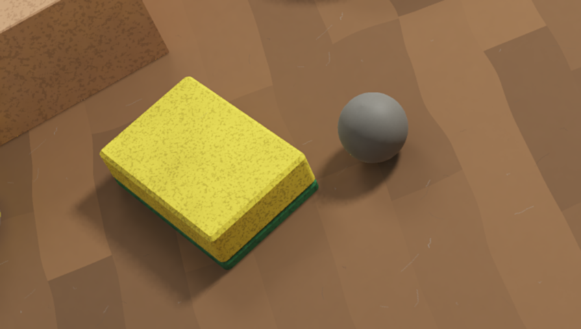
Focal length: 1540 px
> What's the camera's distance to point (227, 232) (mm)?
approx. 761 mm
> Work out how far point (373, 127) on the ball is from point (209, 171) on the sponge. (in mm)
approx. 87 mm
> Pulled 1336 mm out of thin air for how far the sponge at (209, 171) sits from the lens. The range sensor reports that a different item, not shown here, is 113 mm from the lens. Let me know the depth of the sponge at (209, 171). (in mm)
approx. 786 mm
